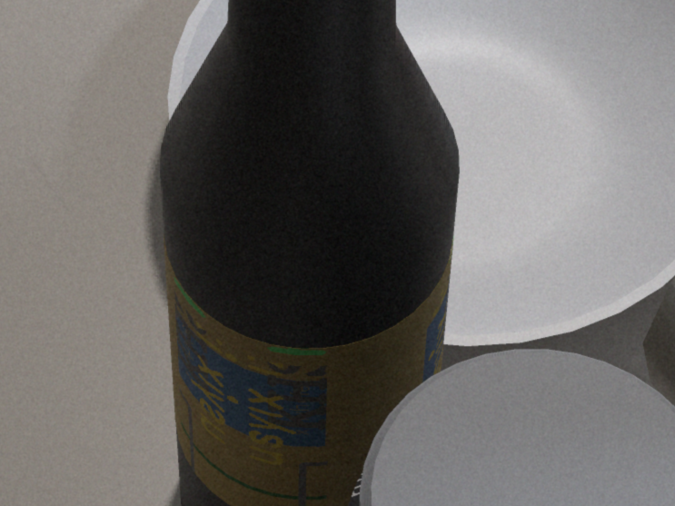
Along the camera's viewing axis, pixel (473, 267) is 0.682m out.
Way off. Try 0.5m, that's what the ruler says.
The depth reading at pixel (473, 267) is 0.5m.
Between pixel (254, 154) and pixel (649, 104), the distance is 0.164m.
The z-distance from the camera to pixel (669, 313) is 0.403m.
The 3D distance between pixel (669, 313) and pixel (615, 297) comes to 0.075m.
